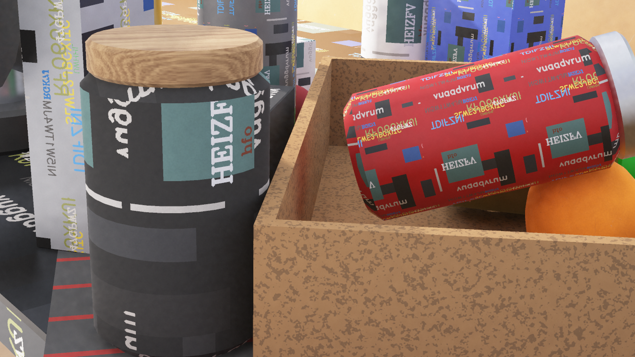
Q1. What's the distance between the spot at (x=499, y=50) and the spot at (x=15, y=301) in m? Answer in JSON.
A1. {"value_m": 0.441}

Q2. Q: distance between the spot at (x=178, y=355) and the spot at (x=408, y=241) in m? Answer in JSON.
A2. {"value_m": 0.117}

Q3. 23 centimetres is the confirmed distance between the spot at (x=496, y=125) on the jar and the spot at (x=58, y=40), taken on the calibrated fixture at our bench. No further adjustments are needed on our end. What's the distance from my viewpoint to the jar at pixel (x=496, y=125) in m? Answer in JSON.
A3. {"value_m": 0.415}

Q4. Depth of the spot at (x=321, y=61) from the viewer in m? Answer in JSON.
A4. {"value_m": 0.679}

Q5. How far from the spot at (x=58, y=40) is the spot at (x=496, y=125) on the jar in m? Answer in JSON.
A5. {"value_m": 0.23}

